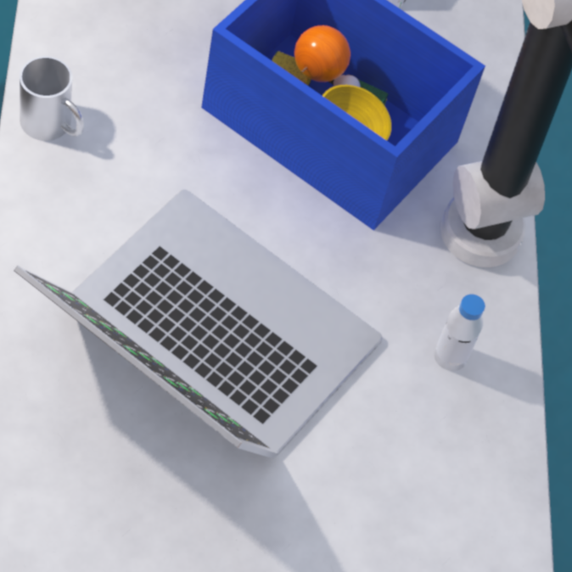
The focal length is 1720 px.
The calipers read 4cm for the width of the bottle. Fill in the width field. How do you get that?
Physical span ≈ 4.0 cm (from the question)
Answer: 4.0 cm
